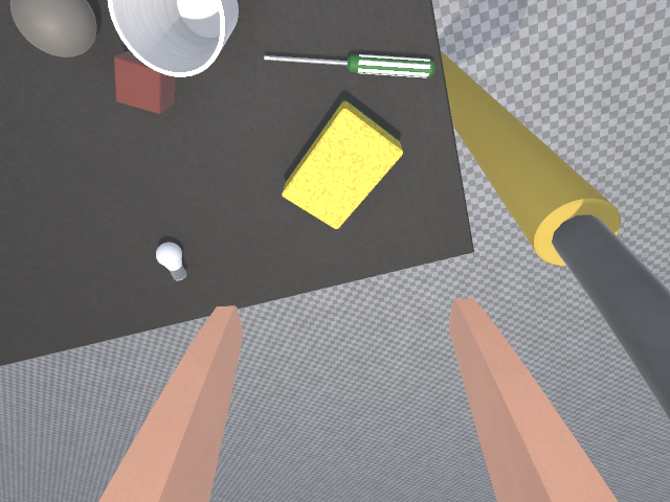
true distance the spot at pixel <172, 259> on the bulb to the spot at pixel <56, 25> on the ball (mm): 247
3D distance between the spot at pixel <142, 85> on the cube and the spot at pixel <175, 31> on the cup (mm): 53
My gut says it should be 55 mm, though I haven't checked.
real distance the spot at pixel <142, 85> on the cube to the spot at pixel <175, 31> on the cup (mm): 53
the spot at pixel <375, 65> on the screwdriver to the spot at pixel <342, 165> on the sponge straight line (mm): 92
